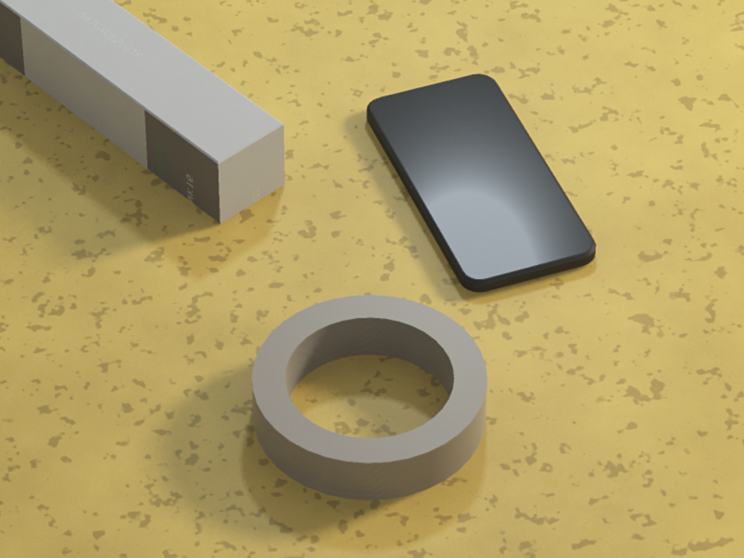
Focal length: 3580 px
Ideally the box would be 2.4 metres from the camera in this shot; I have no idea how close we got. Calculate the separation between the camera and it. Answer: Estimated at 1.73 metres.
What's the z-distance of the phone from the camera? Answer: That's 1.72 metres.
